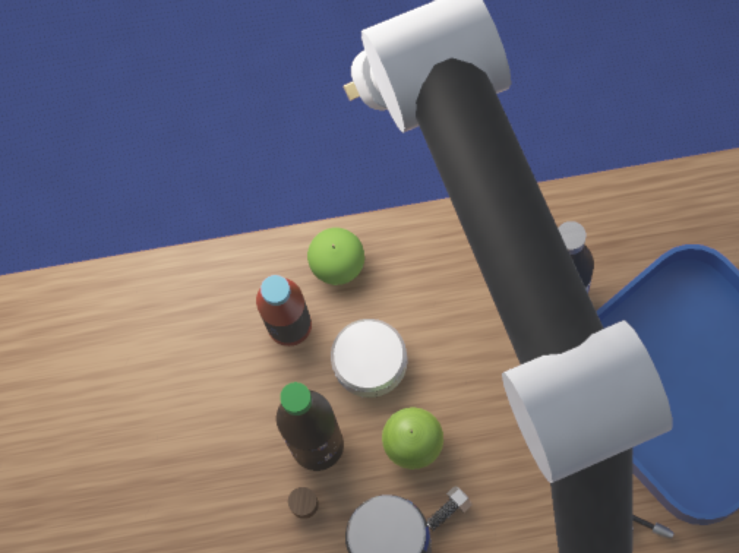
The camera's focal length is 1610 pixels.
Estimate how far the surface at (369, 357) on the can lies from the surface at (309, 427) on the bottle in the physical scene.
0.18 m
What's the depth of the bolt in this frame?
1.77 m
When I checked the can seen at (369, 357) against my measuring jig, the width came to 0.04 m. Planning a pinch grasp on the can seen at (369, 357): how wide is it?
0.04 m
